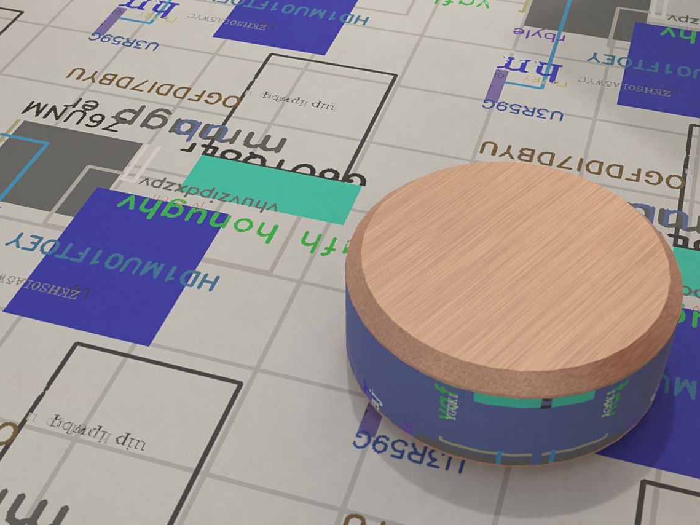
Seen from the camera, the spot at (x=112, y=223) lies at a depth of 33 centimetres.
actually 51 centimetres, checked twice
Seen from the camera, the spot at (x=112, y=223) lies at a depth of 51 centimetres.
